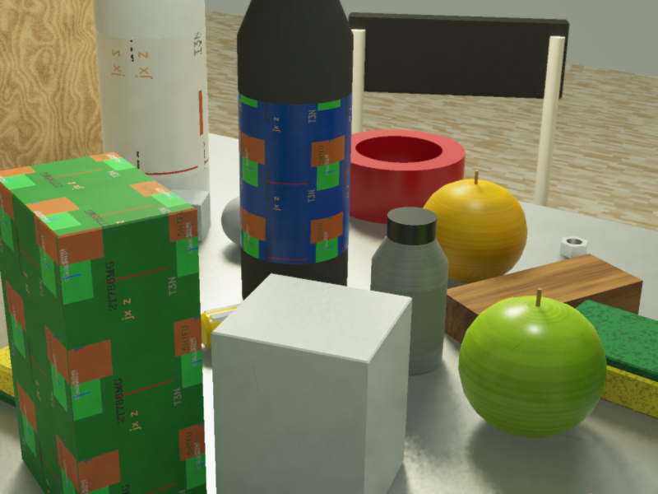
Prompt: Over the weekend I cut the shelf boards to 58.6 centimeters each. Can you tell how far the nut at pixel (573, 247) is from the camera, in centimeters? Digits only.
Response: 82.3

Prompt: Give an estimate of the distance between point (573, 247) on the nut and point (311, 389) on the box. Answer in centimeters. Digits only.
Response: 39.5

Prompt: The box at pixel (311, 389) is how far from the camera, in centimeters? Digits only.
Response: 48.7

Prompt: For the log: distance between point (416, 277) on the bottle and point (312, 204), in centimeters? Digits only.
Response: 10.3

